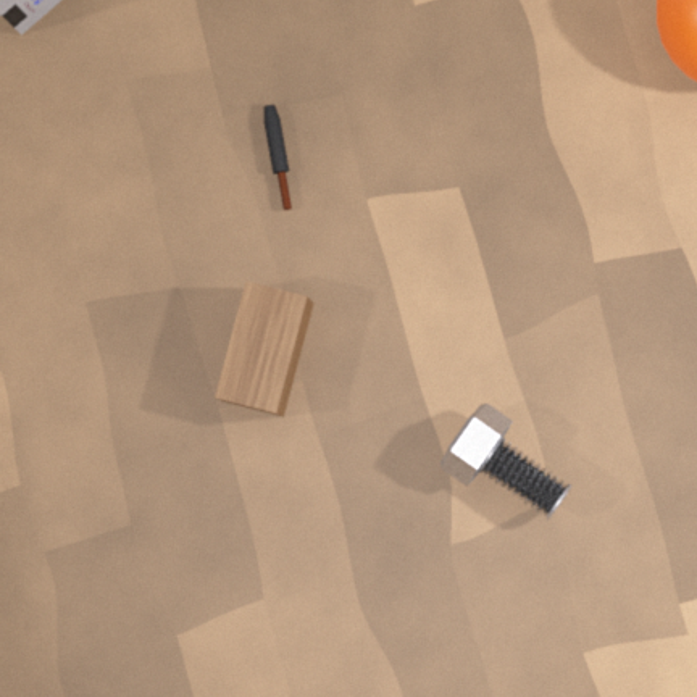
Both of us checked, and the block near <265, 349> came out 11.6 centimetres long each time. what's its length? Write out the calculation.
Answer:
True span = 11.6 cm, as given
So the length is 11.6 cm.
